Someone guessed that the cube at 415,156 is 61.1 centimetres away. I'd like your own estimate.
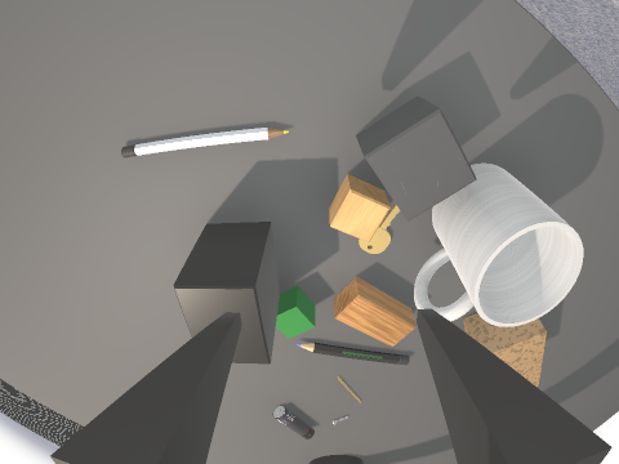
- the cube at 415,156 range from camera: 18 centimetres
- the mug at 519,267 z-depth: 22.2 centimetres
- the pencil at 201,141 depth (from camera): 22 centimetres
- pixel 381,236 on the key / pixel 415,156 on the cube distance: 8.9 centimetres
